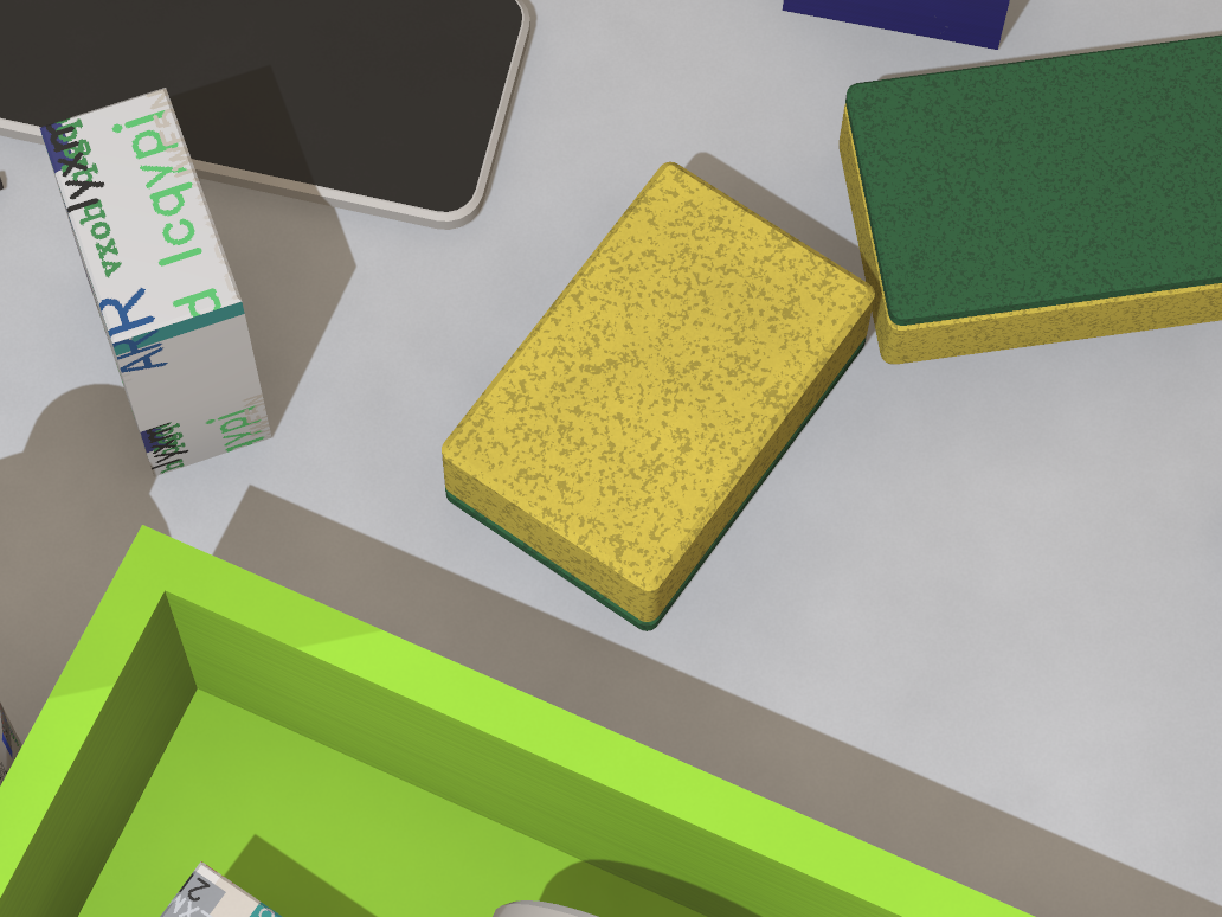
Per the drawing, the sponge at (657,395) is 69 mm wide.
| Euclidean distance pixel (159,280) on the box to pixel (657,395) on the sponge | 129 mm |
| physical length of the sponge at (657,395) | 104 mm |
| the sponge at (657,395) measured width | 69 mm |
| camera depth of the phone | 888 mm |
